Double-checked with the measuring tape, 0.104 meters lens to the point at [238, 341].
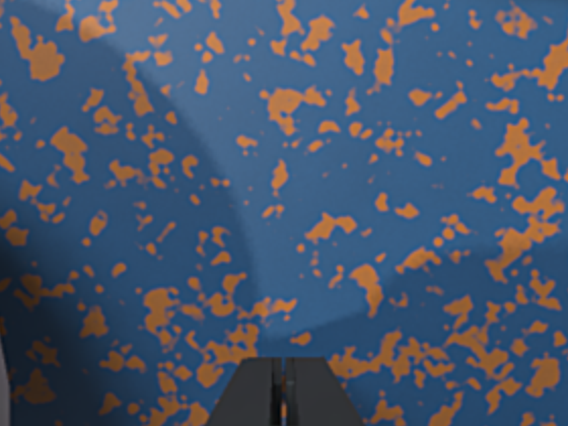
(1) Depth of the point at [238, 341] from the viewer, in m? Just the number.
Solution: 0.104
